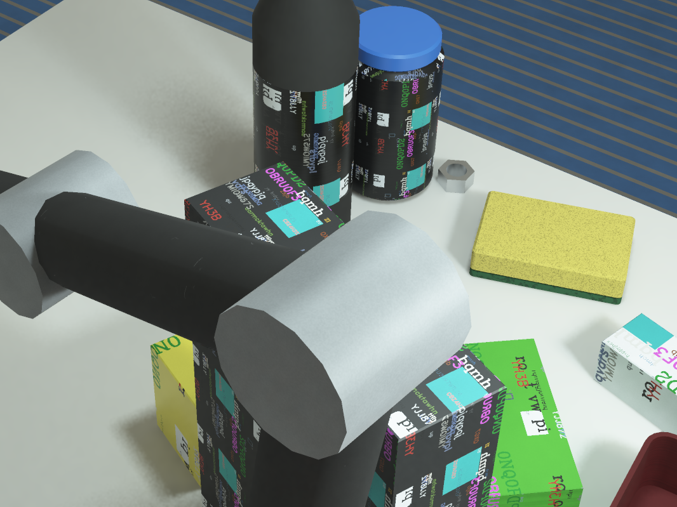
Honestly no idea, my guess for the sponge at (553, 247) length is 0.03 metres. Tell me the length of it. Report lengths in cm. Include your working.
Distance from the camera ≈ 104.4 cm
Endpoints: (477, 231), (629, 261)
Apparent size = √((629 − 477)² + (261 − 231)²) = 155 px
Focal length ≈ 1390 px
True size = distance from the camera × apparent size / focal length = 104.4 × 155 / 1390 = 11.6 cm
